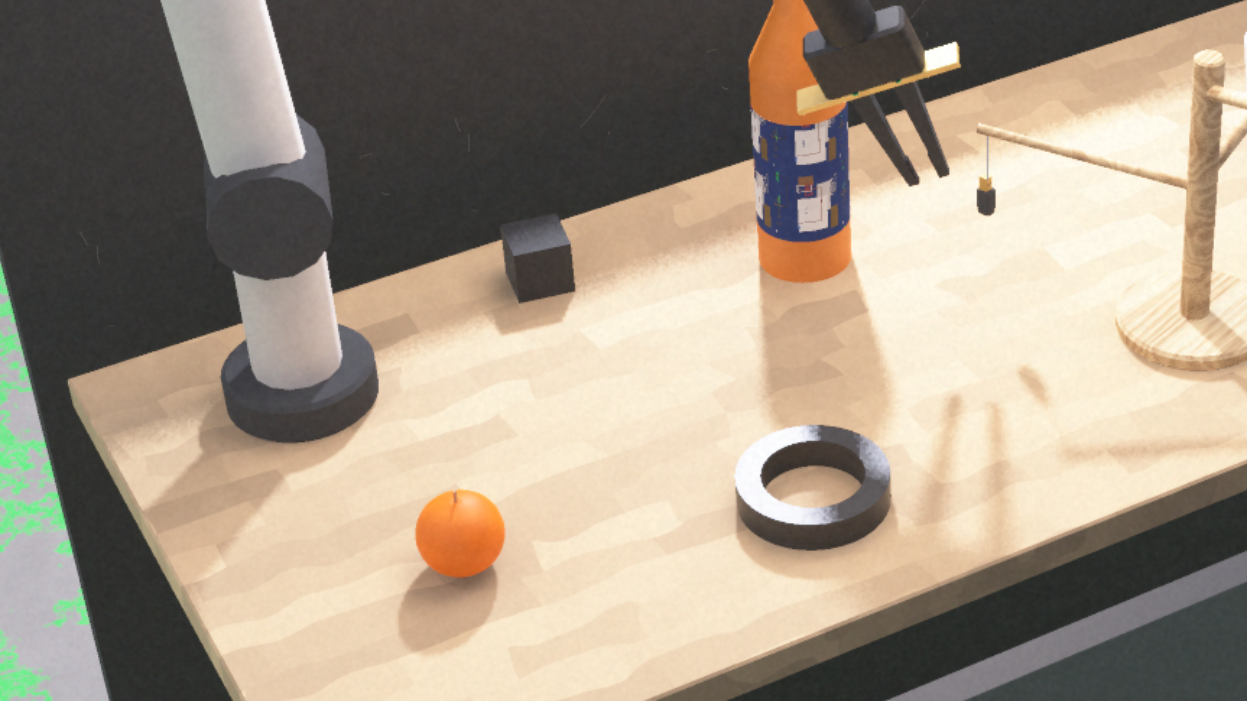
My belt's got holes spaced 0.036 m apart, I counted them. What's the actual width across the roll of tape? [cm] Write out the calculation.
Distance ≈ 198.1 cm
Edge pixels: (736, 487), (890, 487)
Size in the image = 890 − 736 = 154 px
Focal length ≈ 2760 px
Actual size = distance × size in the image / focal length = 198.1 × 154 / 2760 = 11.1 cm
